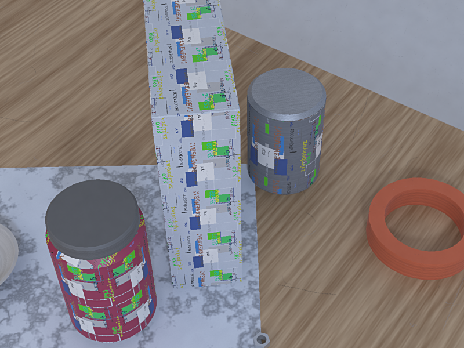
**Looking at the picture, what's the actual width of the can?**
The span of the can from edge to edge is 72 mm.

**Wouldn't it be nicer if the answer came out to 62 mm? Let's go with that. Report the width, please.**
The true width of the can is 72 mm.

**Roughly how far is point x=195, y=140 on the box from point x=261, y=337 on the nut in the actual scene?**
In the real scene, point x=195, y=140 on the box and point x=261, y=337 on the nut are separated by 200 mm, point to point.

